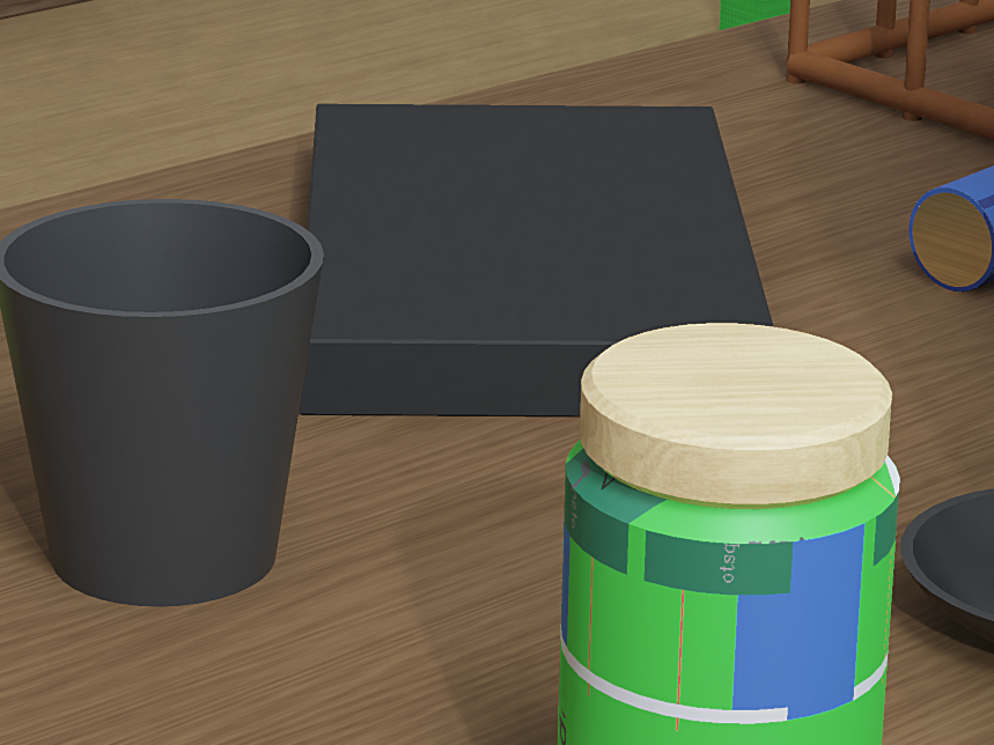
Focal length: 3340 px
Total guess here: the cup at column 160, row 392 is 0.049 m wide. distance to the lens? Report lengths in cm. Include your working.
Real size ≈ 6.8 cm
Opposite edges: (20, 403), (300, 403)
Size in pixels = 300 - 20 = 280 px
Distance from the camera = focal length × real size / size in pixels = 3340 × 6.8 / 280 = 81.1 cm
